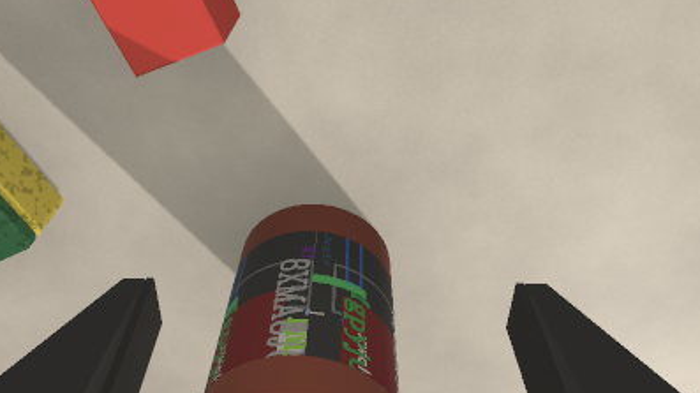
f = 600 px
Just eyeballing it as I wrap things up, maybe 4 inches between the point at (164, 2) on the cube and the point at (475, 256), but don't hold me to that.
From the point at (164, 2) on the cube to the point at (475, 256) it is 5 inches.
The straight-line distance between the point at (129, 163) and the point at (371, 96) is 3 inches.
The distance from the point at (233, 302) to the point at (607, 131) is 5 inches.
